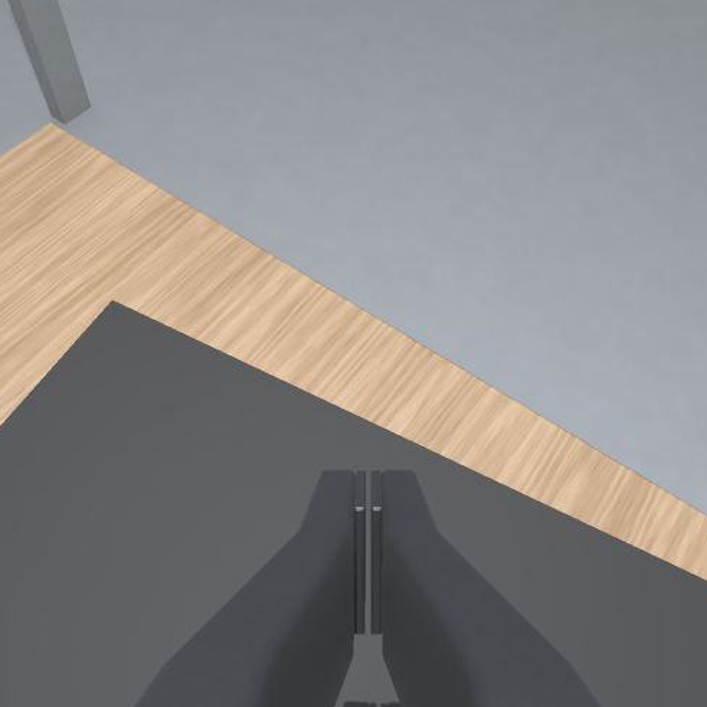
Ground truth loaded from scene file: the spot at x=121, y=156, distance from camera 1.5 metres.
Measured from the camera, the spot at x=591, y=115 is 1.63 metres away.
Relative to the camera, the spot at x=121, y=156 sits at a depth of 1.5 metres.
